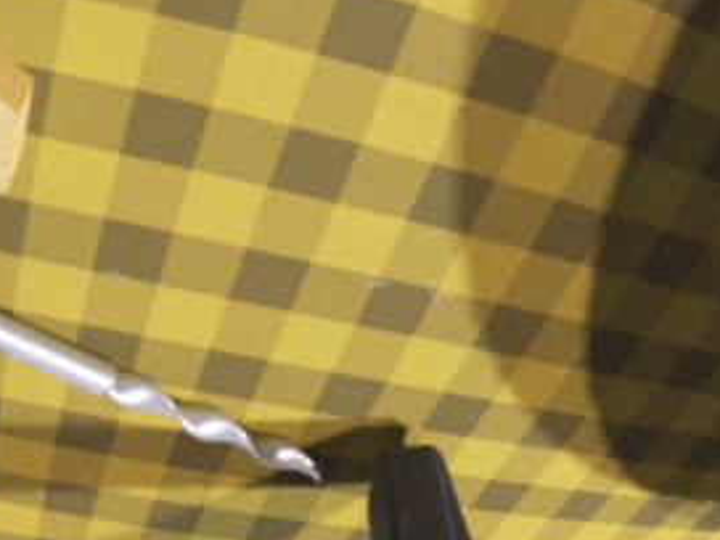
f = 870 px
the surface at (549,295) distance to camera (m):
0.115
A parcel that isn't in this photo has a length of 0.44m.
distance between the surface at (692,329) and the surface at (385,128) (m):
0.06
